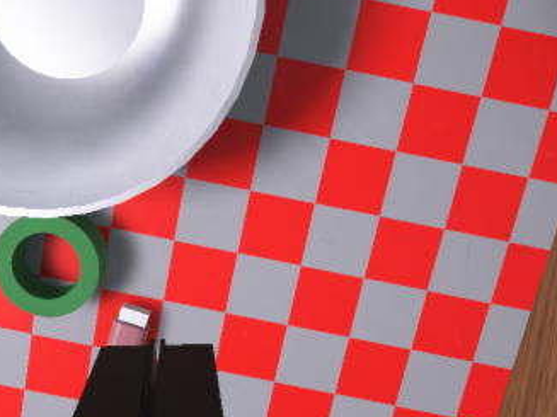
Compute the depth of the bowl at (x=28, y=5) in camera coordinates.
~30.5 centimetres.
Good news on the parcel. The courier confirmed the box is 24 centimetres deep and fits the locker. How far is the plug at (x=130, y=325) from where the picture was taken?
~32.6 centimetres.
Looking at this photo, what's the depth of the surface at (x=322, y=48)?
~31.5 centimetres.
